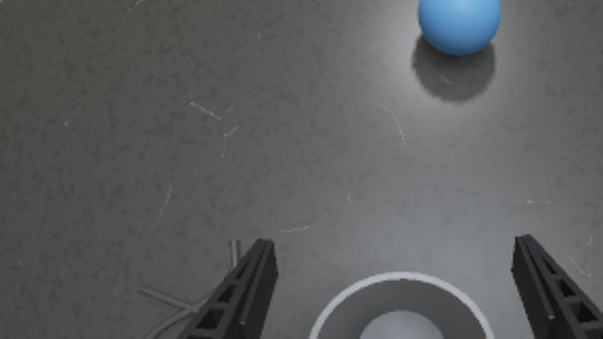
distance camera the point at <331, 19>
359 mm
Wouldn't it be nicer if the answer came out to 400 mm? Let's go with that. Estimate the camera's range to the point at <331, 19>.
359 mm
